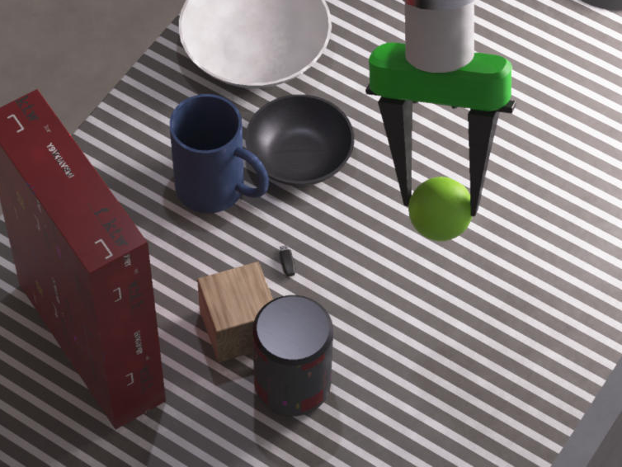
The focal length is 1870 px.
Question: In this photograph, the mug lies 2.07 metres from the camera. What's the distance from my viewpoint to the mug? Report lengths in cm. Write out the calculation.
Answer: Distance from the camera ~ 207.0 cm (your figure)
There's nothing to calculate: the depth is 207.0 cm.
